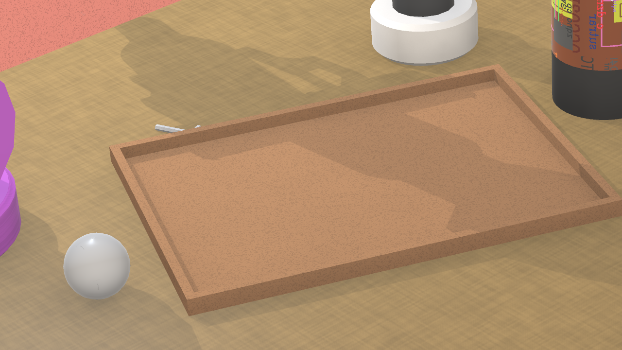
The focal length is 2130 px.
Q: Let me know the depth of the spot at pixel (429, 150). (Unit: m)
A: 1.51 metres
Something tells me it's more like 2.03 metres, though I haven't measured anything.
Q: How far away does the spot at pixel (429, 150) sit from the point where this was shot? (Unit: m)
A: 1.51 metres
